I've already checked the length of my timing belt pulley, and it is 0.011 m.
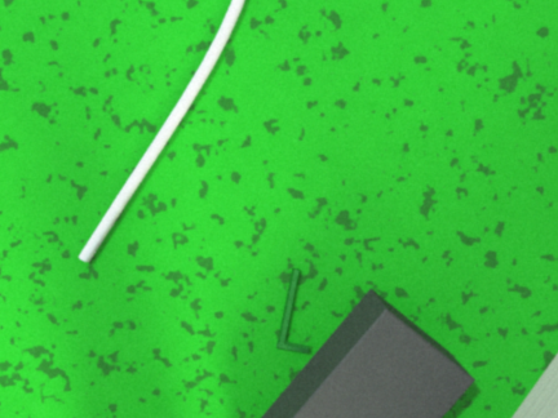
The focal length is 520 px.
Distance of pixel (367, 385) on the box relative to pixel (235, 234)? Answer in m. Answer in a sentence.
I get 0.09 m.

